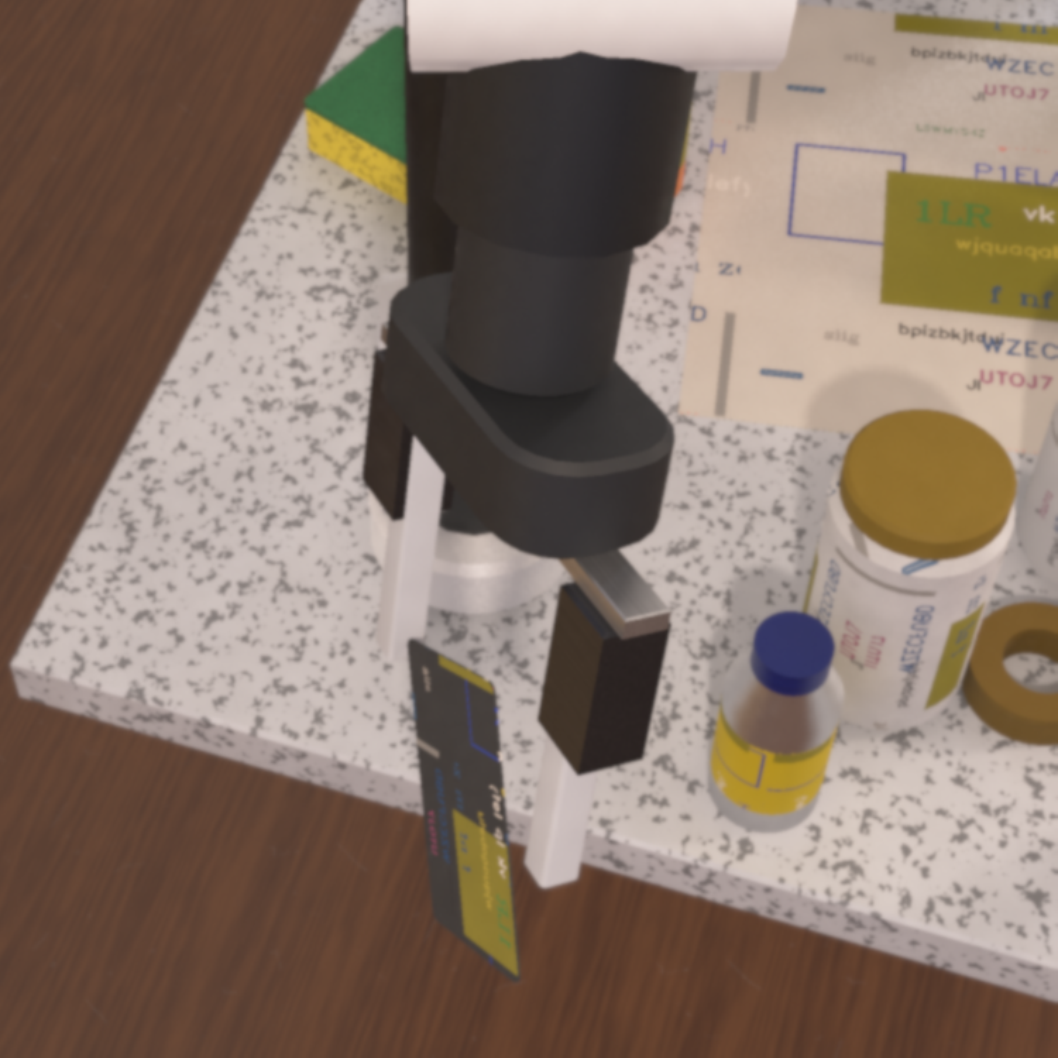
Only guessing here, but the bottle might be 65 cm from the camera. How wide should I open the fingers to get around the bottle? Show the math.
Depth: about 83.8 cm
Edge pixels: (719, 707), (834, 735)
Apparent size = sqrt((834 - 719)^2 + (735 - 707)^2) = 118 px
Focal length: about 2190 px
Real size = depth * apparent size / focal length = 83.8 * 118 / 2190 = 4.5 cm
